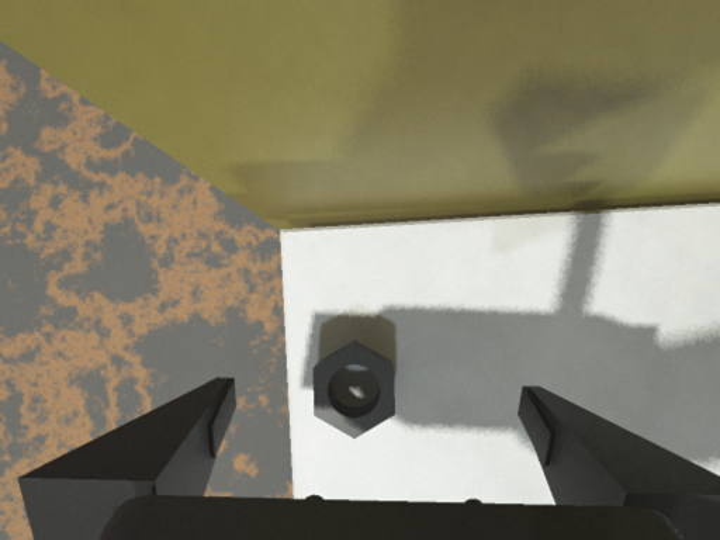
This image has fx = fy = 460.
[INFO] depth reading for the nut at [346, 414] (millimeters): 223
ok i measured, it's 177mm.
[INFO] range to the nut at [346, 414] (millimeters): 177
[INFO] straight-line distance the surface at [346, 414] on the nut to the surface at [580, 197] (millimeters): 129
